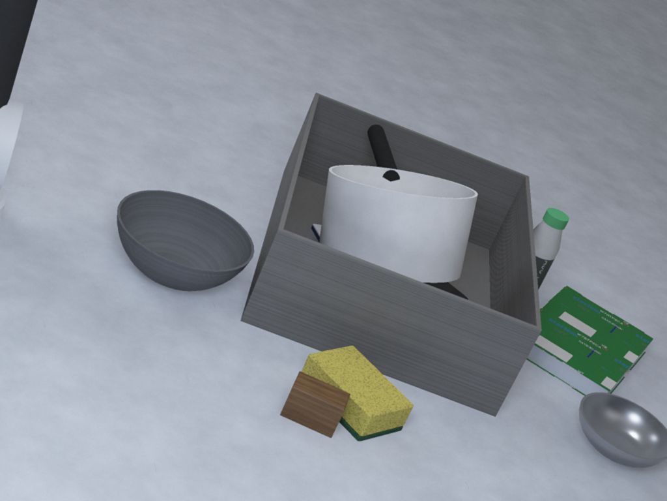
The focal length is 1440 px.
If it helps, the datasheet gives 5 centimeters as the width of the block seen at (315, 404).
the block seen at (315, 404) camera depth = 127 centimeters
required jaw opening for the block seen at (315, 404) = 5 centimeters
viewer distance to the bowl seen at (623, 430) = 147 centimeters
